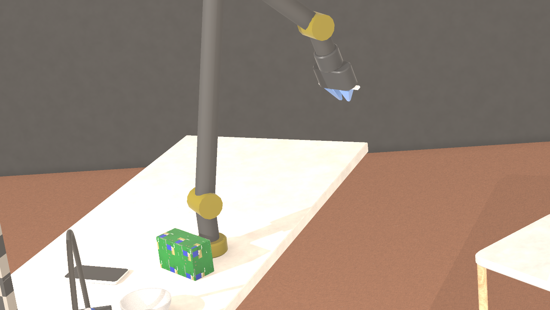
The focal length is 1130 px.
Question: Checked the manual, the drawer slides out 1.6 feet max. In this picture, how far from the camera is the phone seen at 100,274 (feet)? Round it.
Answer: ~9 feet

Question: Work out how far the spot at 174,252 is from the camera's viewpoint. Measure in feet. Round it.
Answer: ~8 feet

